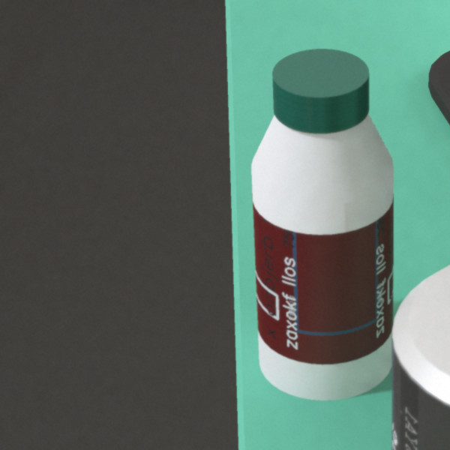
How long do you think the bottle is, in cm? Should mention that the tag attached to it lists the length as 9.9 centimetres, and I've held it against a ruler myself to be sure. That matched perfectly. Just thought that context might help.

9.9 cm

